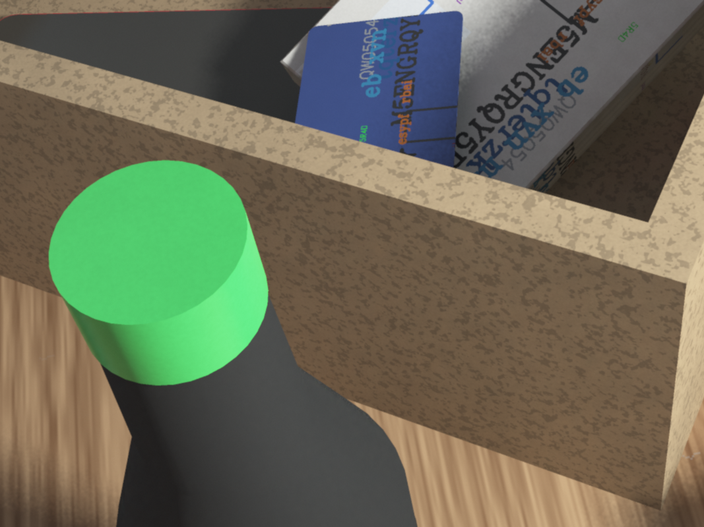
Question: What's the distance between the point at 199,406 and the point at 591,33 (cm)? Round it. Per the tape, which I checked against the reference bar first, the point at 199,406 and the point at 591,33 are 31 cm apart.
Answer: 31 cm

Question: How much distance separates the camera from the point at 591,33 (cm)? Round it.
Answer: 51 cm

